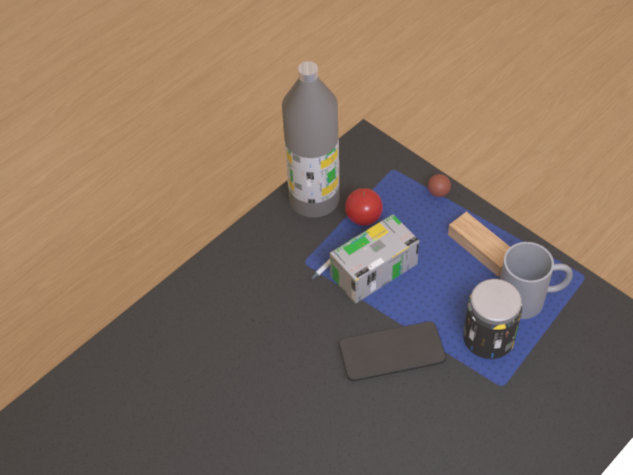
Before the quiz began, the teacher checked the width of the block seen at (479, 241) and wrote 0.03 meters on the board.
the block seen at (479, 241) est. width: 0.03 meters
